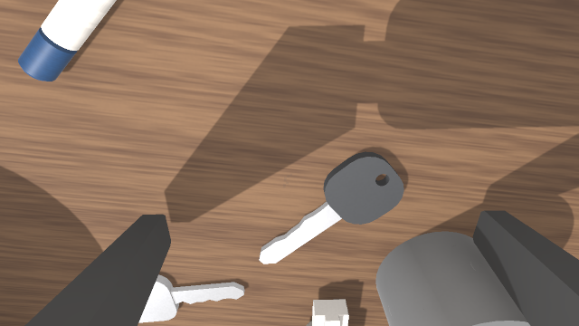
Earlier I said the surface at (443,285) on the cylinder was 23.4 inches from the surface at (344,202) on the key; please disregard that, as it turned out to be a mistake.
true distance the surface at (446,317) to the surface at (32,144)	4.7 inches.
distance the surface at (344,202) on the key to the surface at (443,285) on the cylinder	1.4 inches.
